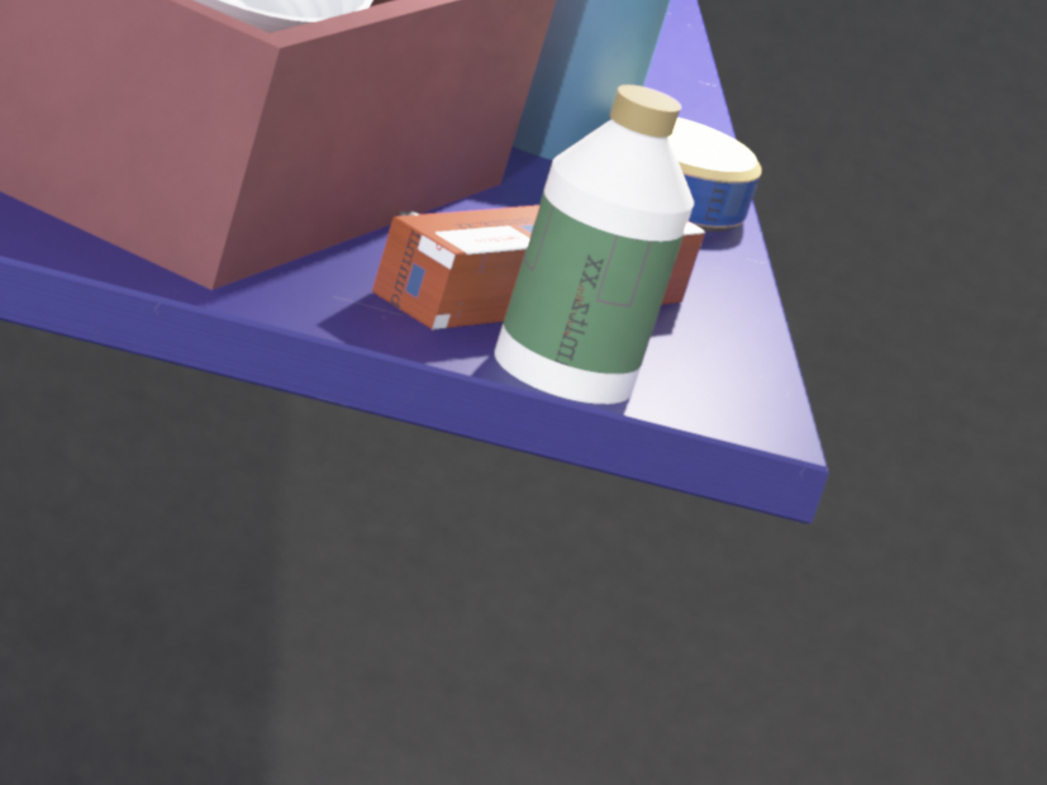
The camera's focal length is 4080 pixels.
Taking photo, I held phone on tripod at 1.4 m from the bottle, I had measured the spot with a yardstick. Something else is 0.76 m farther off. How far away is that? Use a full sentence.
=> Going by the figure you gave, it's 2.16 m.
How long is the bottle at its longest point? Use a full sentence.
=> The span of the bottle along its longest direction is 0.11 m.
